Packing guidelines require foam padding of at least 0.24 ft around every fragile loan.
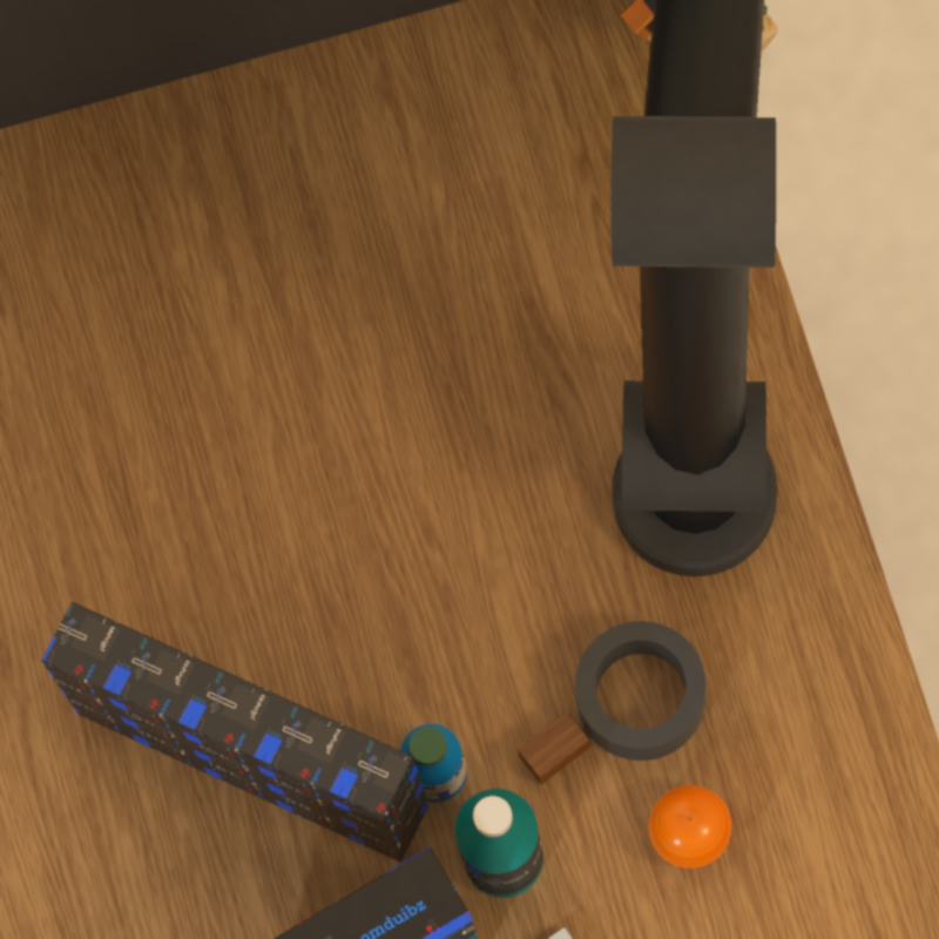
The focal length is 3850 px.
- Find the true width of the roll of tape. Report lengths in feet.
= 0.4
